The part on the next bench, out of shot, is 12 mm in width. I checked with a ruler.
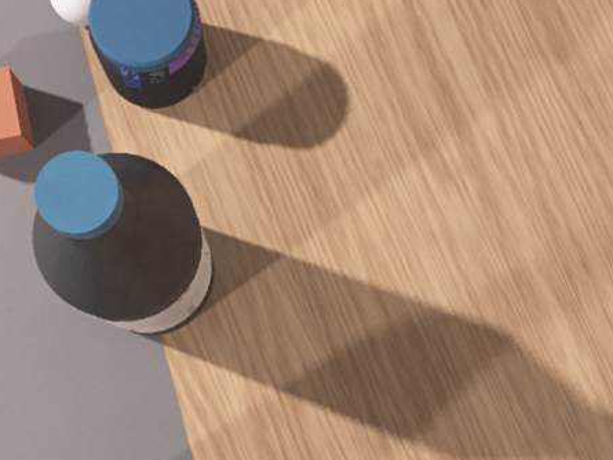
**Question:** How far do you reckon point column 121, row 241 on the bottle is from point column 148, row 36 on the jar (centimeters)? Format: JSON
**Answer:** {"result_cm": 20.5}

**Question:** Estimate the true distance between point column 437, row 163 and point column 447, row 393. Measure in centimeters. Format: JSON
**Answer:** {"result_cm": 14.2}

